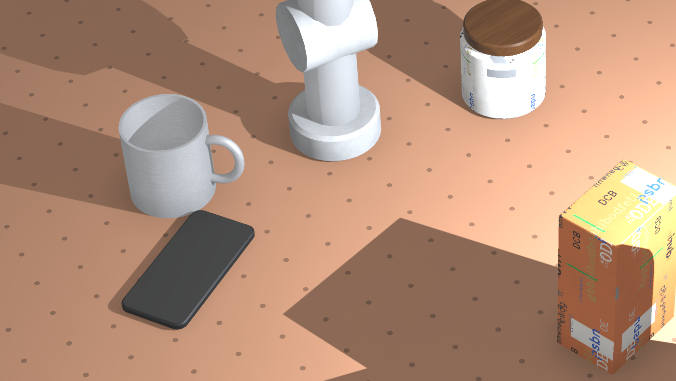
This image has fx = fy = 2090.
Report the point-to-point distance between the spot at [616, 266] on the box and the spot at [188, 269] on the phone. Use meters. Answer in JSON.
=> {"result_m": 0.45}
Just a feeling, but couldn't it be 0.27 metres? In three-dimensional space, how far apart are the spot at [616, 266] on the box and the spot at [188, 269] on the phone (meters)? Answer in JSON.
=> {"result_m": 0.45}
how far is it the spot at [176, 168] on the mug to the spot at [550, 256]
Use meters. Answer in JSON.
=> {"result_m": 0.38}
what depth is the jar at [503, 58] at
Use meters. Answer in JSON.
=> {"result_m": 2.15}
